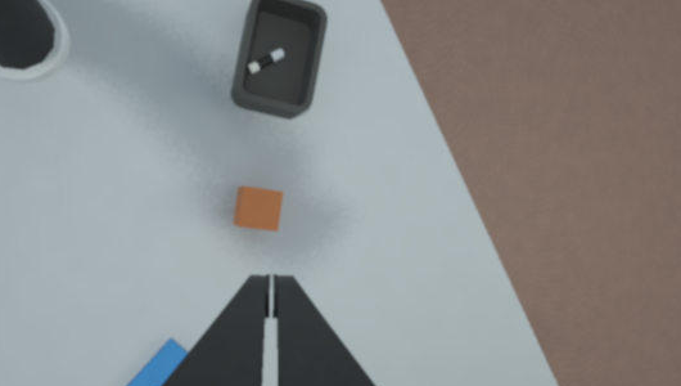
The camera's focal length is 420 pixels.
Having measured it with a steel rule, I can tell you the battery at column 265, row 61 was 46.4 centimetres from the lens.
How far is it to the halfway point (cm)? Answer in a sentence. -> Going by the figure you gave, it's 23.2 centimetres.
